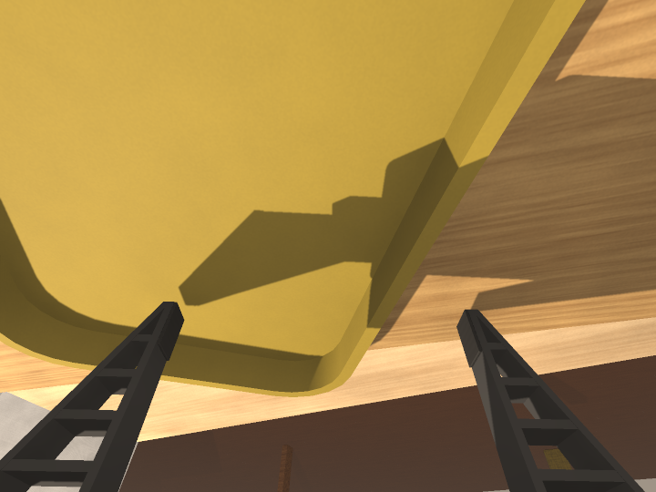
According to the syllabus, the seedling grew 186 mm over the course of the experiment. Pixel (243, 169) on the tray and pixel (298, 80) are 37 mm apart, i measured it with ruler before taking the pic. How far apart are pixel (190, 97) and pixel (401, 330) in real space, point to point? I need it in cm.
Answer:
It comes to 15.2 centimetres.
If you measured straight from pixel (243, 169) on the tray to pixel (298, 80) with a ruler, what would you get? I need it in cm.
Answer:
The answer is 3.7 centimetres.
